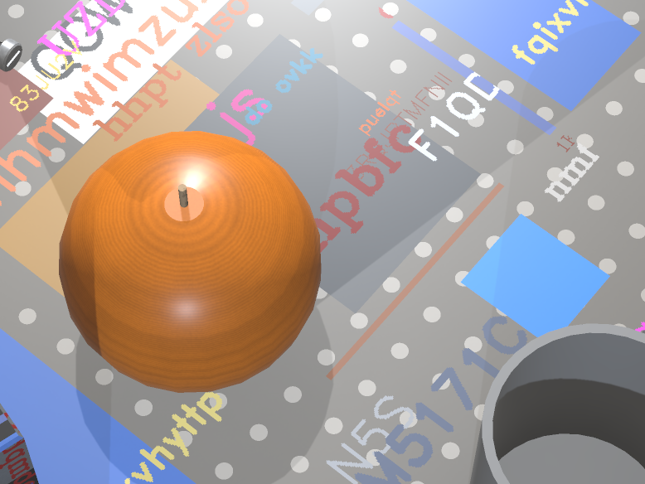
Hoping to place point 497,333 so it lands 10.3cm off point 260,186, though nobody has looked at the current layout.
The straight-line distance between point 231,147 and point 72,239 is 5.7cm.
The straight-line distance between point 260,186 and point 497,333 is 10.7cm.
